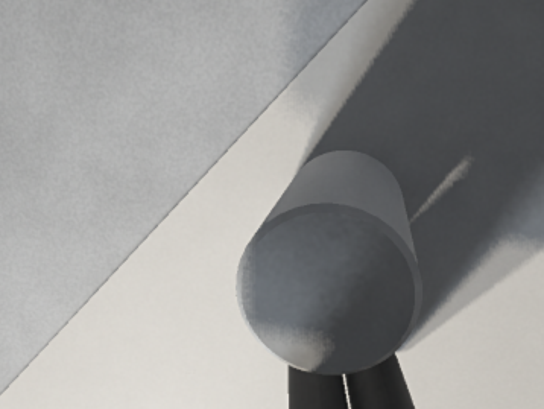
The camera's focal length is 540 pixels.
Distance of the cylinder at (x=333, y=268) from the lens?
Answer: 6.6 centimetres
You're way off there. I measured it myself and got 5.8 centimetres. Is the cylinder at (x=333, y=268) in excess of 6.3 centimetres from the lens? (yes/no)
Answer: No
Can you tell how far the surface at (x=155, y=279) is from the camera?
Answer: 10.7 centimetres
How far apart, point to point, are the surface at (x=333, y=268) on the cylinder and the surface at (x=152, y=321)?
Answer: 6.2 centimetres
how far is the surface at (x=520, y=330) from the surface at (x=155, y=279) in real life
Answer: 7 centimetres
